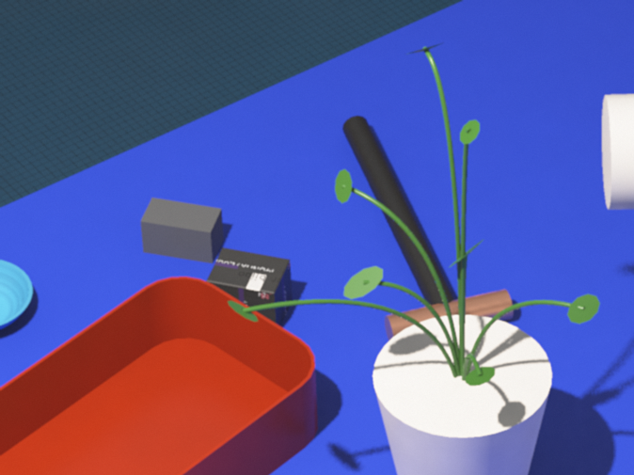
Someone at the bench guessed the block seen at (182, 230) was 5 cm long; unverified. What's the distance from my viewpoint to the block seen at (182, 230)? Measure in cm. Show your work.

Real size ≈ 7.6 cm
Opposite edges: (140, 223), (223, 237)
Size in pixels = √((223 - 140)² + (237 - 223)²) = 84 px
Focal length ≈ 3210 px
Depth = focal length × real size / size in pixels = 3210 × 7.6 / 84 = 290.4 cm
